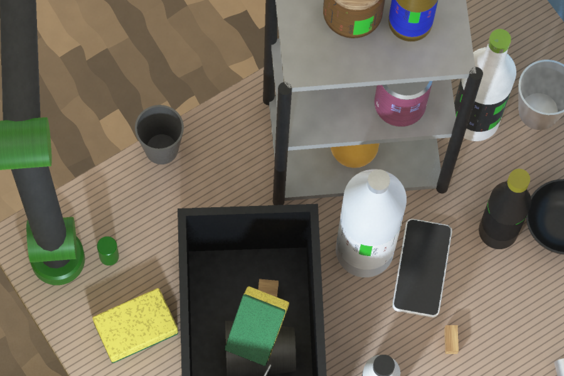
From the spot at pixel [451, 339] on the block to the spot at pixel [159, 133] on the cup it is 55 centimetres.
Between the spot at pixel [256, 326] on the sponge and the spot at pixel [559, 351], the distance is 47 centimetres.
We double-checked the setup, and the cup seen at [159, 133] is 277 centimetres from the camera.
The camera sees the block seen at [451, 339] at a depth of 266 centimetres.
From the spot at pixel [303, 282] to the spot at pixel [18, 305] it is 95 centimetres.
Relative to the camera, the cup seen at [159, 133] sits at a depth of 277 centimetres.
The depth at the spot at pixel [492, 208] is 261 centimetres.
